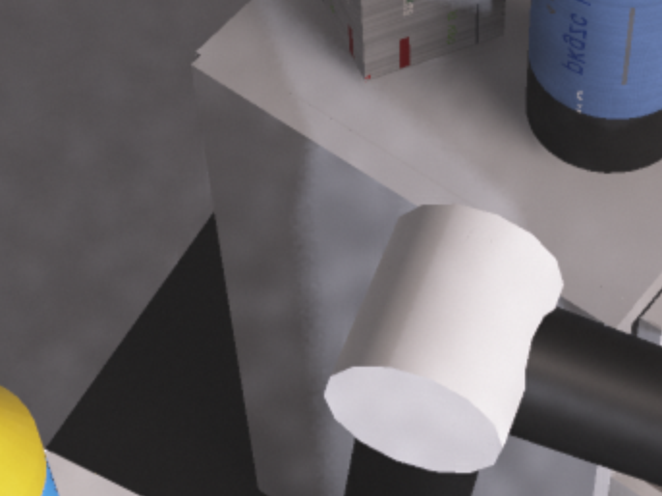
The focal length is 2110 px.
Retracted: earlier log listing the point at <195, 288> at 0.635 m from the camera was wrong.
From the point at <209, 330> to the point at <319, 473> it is 0.191 m.
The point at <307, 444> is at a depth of 1.233 m.
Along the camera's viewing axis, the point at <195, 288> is 1.431 m out.
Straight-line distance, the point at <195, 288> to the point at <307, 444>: 0.23 m.
